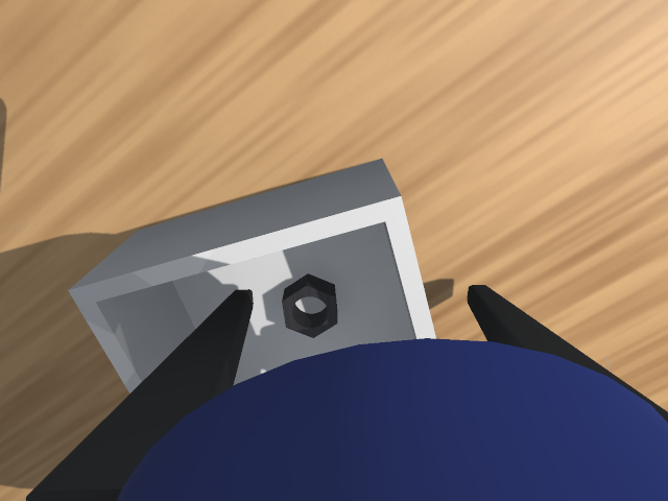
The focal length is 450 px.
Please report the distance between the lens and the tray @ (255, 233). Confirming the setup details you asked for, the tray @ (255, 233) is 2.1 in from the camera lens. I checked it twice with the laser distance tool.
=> You said it's 2.1 in.
